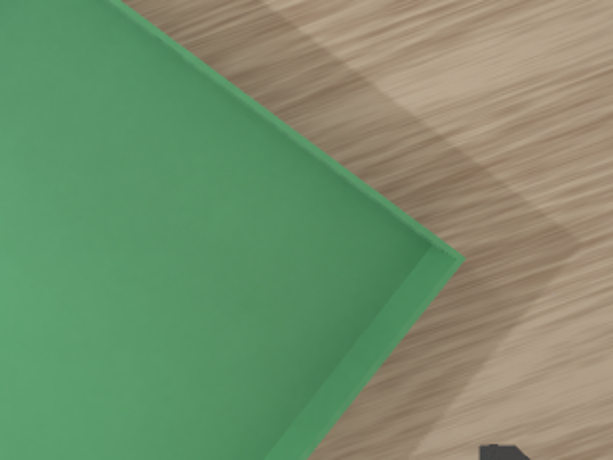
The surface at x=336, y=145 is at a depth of 26 cm.
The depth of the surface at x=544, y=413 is 29.6 cm.
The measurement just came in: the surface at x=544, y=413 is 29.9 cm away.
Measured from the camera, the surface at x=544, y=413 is 29.9 cm away.
